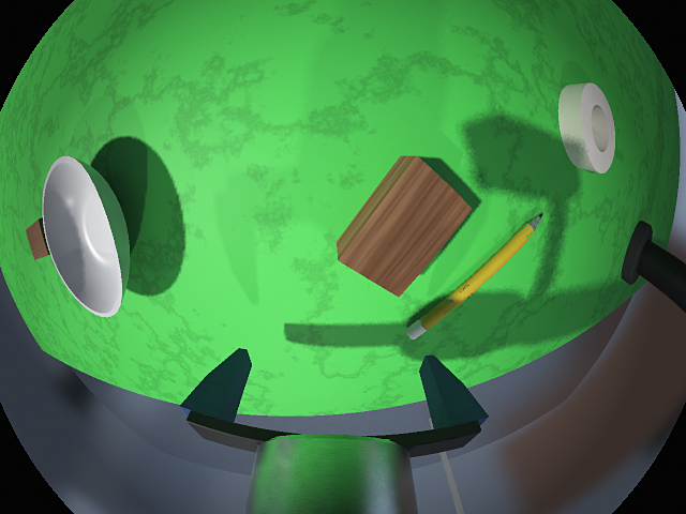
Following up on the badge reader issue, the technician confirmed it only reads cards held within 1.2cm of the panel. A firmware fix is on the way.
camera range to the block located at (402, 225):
8.5cm
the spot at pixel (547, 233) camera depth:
11.3cm
